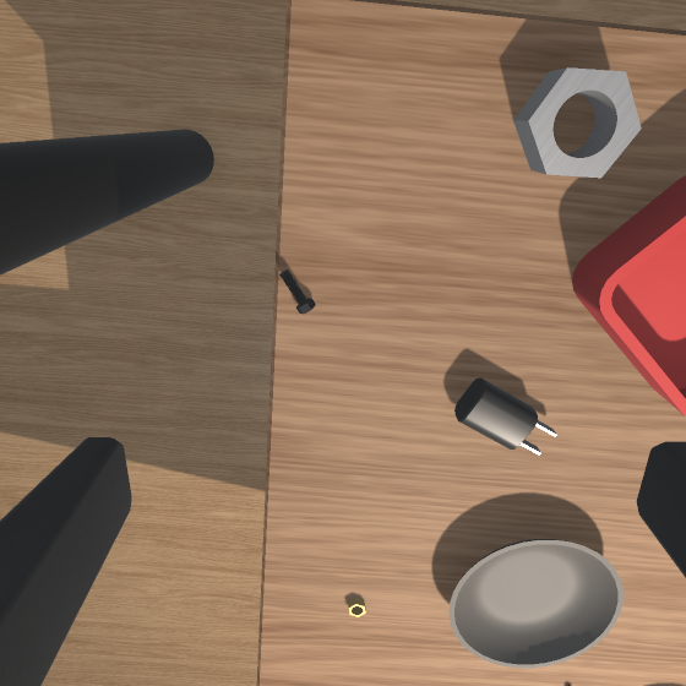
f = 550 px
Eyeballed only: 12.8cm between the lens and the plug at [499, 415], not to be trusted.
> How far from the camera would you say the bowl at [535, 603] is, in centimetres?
32.9 cm
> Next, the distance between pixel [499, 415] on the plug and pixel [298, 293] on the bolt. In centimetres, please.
11.3 cm
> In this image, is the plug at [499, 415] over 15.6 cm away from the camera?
yes
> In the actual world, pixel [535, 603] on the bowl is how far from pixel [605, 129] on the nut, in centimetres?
26.6 cm
